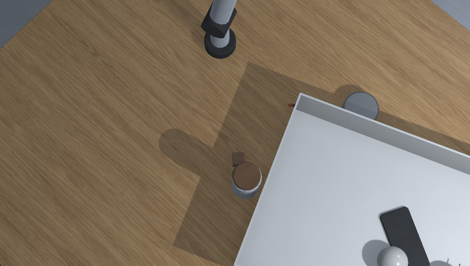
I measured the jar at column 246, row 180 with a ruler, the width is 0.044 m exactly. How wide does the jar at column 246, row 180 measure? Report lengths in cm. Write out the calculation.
True span = 4.4 cm (as stated)
No estimate is needed, so the answer is 4.4 cm.
